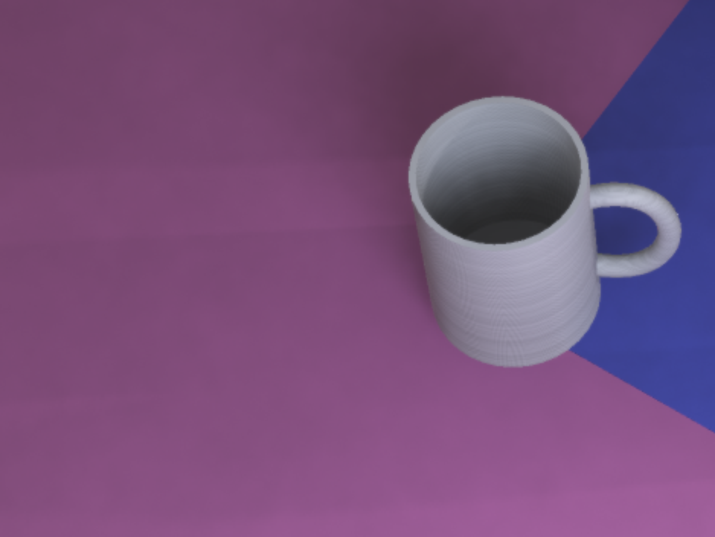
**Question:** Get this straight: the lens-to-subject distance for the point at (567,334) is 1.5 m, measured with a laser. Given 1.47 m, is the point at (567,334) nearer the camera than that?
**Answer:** no

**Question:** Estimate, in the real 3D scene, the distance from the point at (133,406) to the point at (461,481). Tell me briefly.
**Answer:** I get 0.16 m.

